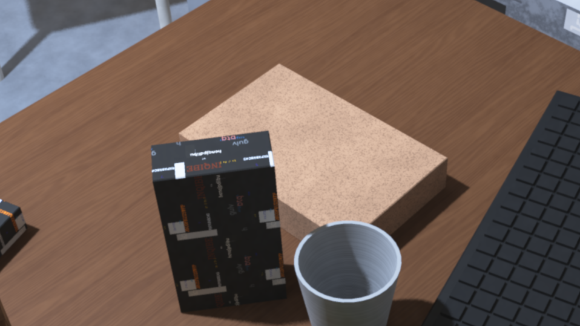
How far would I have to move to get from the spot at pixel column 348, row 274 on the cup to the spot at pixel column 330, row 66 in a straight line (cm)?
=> 32 cm
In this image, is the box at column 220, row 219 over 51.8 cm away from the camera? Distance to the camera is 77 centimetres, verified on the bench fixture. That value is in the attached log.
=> yes
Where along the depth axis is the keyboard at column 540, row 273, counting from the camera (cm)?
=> 83.4 cm
